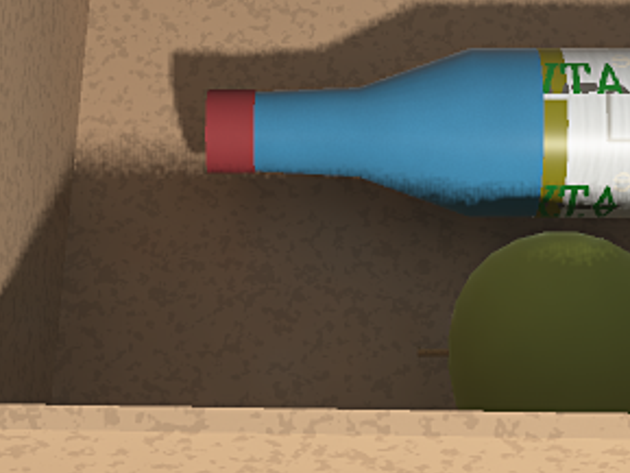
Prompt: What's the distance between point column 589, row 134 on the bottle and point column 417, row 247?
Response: My estimate is 7.9 cm.

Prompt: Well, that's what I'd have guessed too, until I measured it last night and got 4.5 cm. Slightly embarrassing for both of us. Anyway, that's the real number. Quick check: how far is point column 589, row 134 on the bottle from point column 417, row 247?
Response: The stated value is 4.5 cm.

